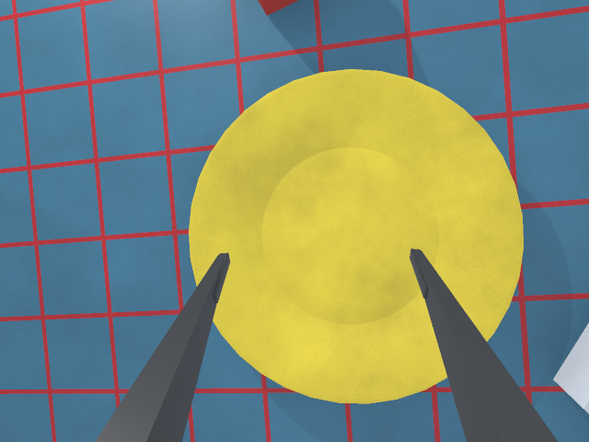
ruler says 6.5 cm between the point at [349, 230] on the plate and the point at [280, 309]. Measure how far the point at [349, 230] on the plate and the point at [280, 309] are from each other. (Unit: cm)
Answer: 6.5cm
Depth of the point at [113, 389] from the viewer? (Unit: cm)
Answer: 26cm
